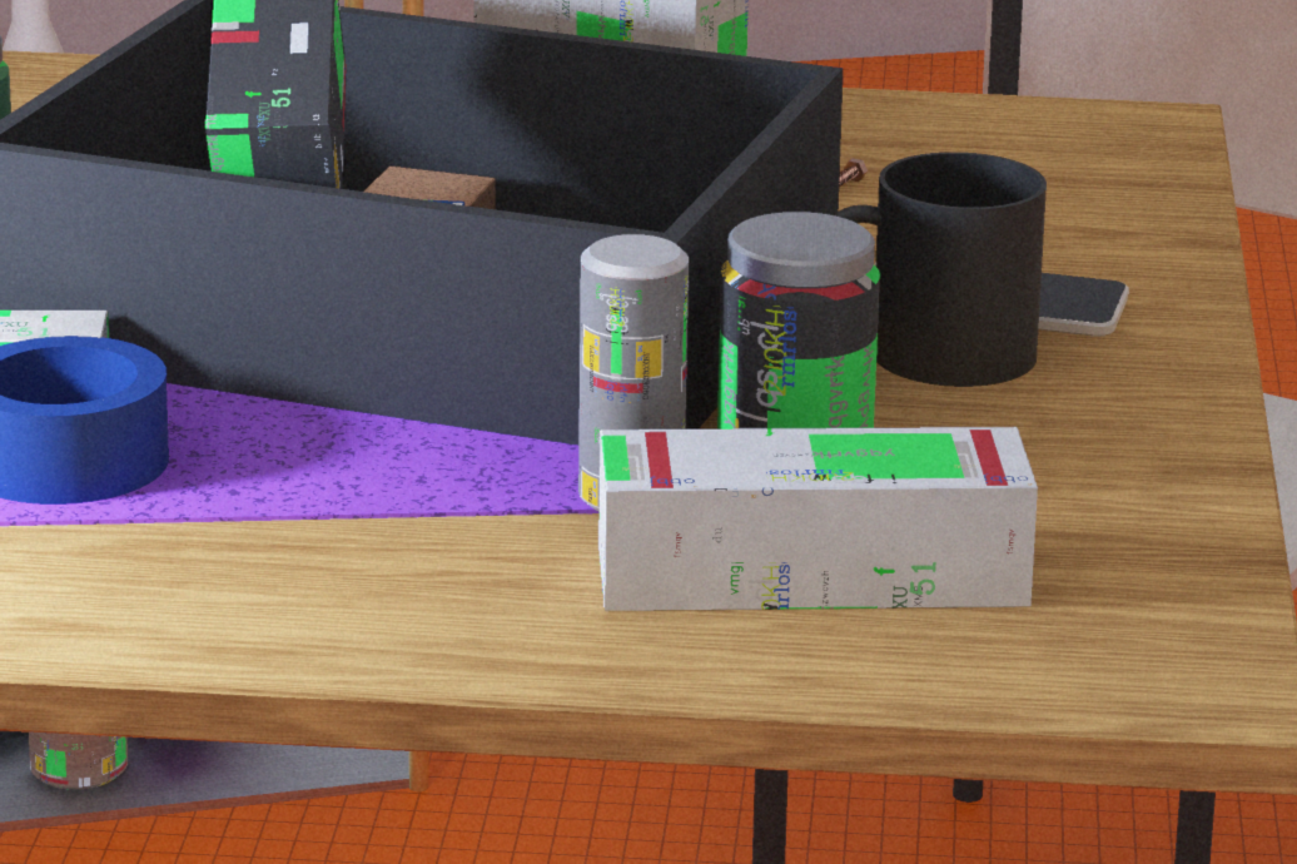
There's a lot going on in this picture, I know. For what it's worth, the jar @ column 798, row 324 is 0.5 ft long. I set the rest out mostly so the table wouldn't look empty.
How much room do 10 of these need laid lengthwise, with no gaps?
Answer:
That comes to 5 ft.
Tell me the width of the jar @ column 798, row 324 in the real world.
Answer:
For the jar @ column 798, row 324, the width is 0.4 ft.
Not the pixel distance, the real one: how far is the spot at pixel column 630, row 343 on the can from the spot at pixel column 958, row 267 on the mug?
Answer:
Taking depth into account, the spot at pixel column 630, row 343 on the can and the spot at pixel column 958, row 267 on the mug are 1.1 ft apart.
